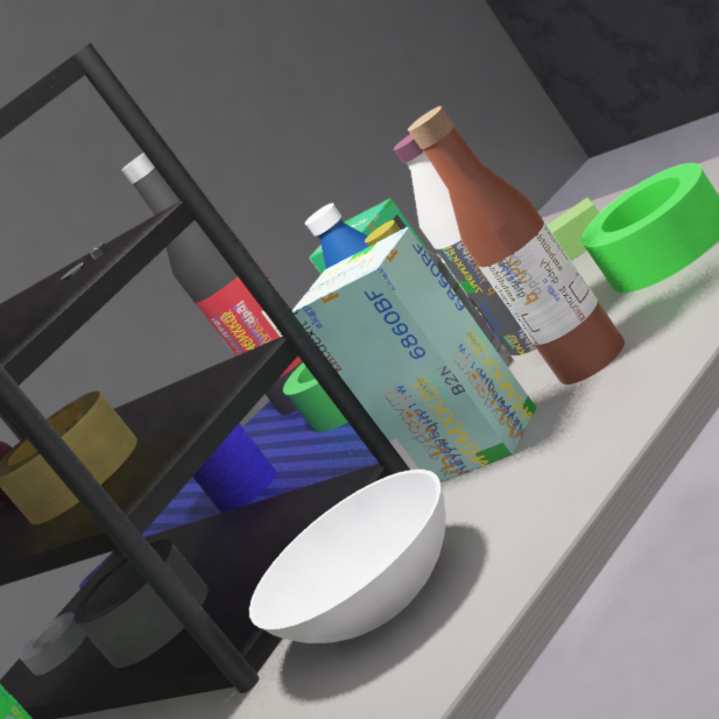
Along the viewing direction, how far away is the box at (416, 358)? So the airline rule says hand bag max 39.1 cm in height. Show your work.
Physical size ≈ 18.7 cm
Endpoints: (343, 260), (488, 463)
Size in the image = √((488 − 343)² + (463 − 260)²) = 249 px
Focal length ≈ 1510 px
Distance from the camera = focal length × physical size / size in the image = 1510 × 18.7 / 249 = 113.4 cm
